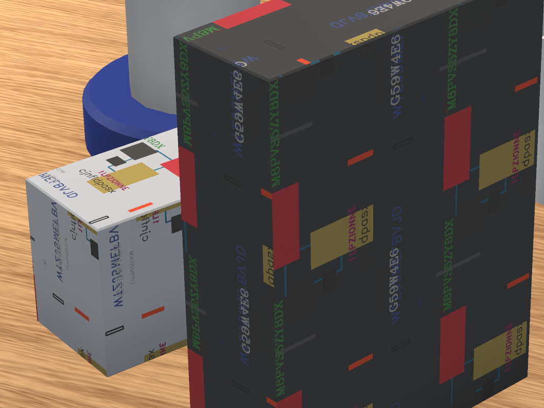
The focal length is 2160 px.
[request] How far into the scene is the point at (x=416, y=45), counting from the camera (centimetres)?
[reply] 88
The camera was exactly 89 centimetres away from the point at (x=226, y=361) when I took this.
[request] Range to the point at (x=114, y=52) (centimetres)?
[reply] 131
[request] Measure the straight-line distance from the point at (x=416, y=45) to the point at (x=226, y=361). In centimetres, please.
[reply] 15
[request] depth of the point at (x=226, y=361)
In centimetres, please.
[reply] 89
